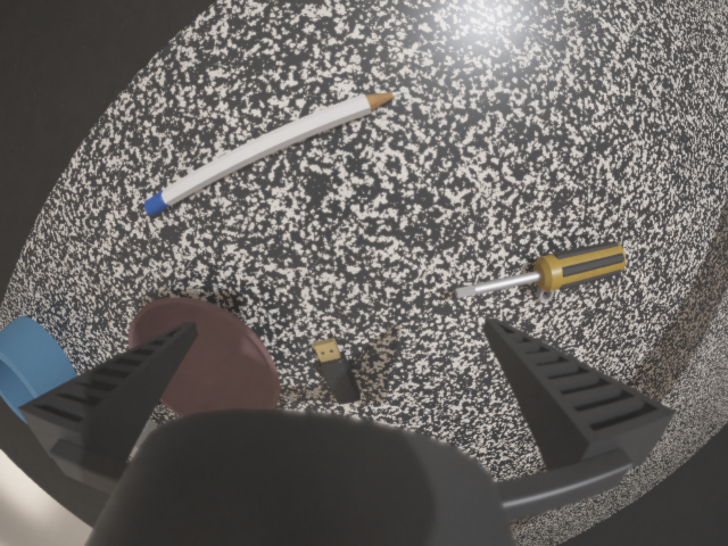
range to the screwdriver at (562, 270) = 15 centimeters
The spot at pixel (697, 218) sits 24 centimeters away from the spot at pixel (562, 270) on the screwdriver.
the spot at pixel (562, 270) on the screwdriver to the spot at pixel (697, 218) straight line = 24 centimeters
